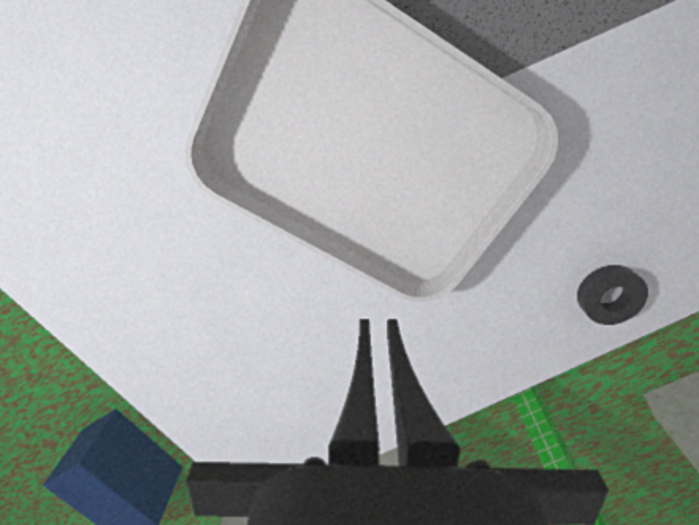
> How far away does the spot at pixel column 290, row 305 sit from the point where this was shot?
55 centimetres
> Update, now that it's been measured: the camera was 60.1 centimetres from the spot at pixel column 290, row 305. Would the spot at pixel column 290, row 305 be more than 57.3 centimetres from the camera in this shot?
Yes
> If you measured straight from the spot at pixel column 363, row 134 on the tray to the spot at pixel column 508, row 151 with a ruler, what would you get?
15.9 centimetres
